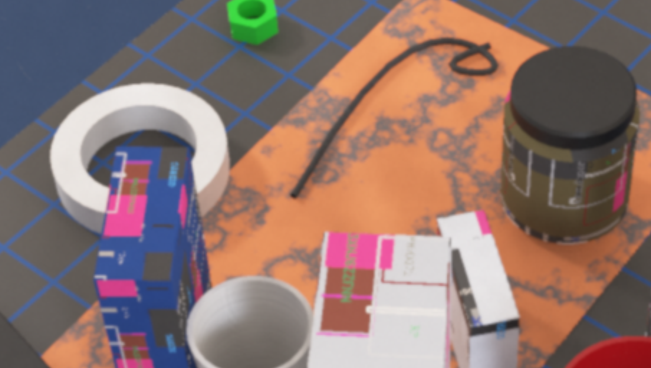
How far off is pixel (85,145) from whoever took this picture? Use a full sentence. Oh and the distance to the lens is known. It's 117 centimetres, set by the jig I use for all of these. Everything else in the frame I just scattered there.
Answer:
Relative to the camera, pixel (85,145) sits at a depth of 117 centimetres.
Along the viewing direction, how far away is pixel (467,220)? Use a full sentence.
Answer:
The distance between the lens and pixel (467,220) is 103.9 centimetres.
